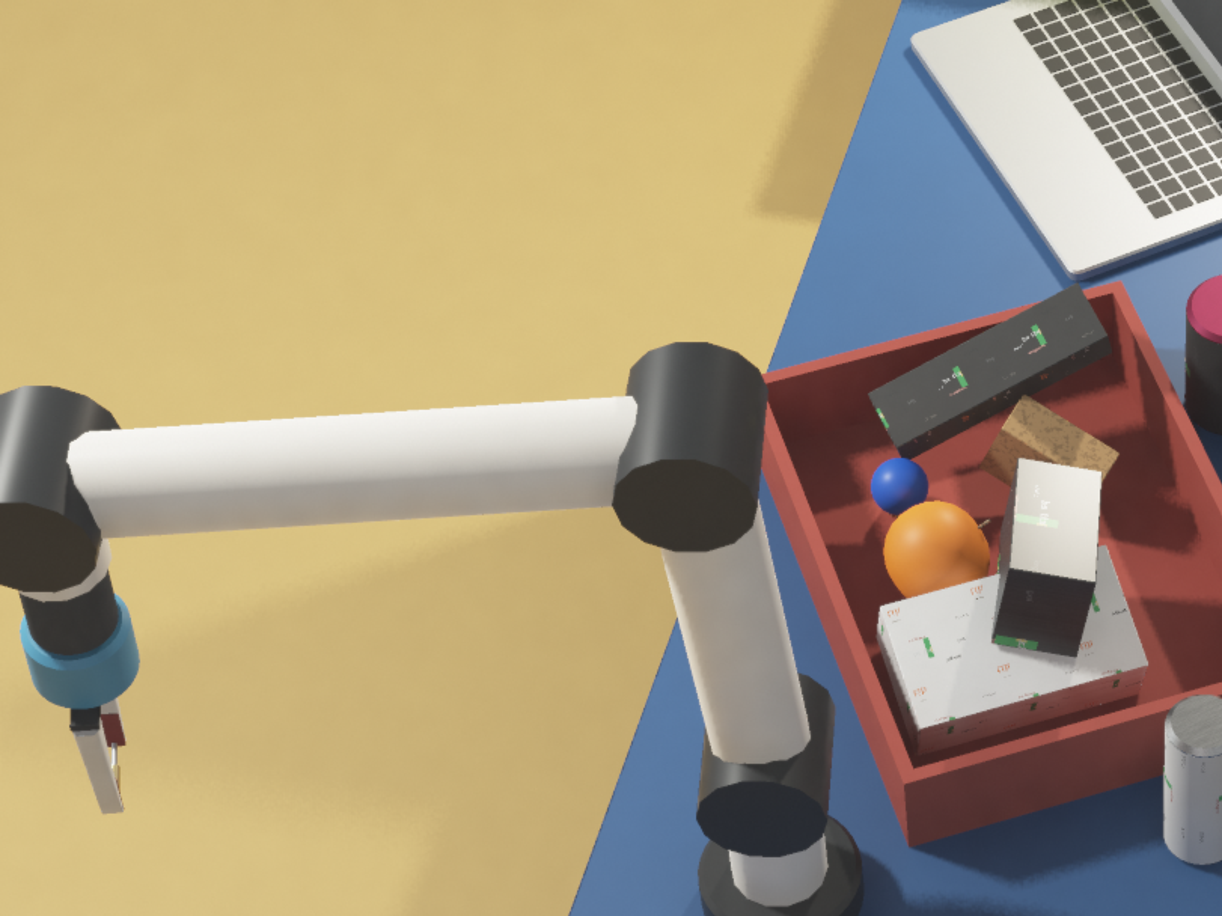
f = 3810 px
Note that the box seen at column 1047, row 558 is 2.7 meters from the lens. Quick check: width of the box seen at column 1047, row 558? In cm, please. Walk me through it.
Distance: about 270.0 cm (given)
Edges: (999, 549), (1096, 565)
Span in the image = sqrt((1096 - 999)^2 + (565 - 549)^2) = 98 px
True span = distance * span in the image / focal length = 270.0 * 98 / 3810 = 6.9 cm
